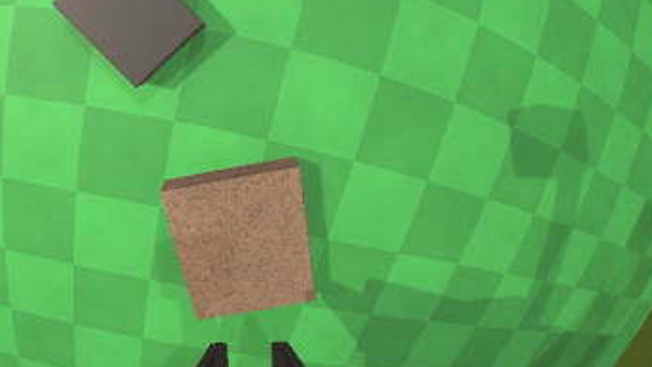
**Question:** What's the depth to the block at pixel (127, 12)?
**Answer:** Approx. 15.2 centimetres.

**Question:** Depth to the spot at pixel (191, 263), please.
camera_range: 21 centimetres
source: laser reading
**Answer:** 21 centimetres.

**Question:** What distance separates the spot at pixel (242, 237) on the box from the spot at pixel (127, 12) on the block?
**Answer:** Approx. 12.9 centimetres.

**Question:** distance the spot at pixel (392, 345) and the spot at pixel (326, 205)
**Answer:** Approx. 13.4 centimetres.

